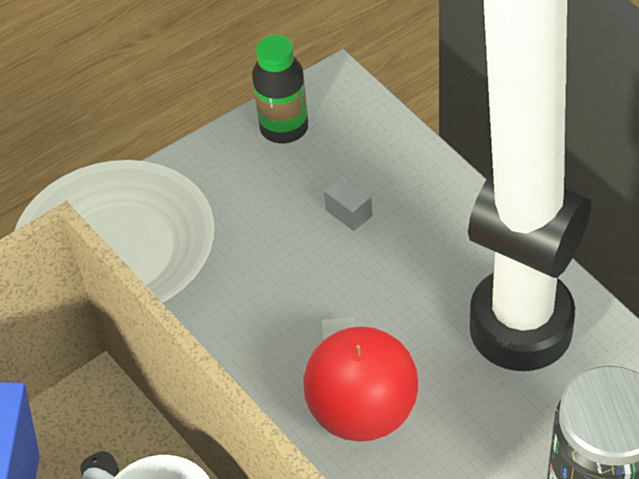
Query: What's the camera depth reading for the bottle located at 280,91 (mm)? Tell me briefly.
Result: Maybe 1200 mm.
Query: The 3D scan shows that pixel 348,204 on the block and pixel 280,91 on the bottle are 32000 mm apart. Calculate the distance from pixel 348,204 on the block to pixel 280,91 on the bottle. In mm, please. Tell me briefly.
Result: I think there's been a mix-up: it looks like 114 mm, not 32000 mm.
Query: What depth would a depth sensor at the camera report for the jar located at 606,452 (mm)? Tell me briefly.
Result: About 913 mm from the camera.
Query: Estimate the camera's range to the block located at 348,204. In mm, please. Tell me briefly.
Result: Looks like 1171 mm.
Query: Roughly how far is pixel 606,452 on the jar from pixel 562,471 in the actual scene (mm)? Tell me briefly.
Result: Just about 54 mm.
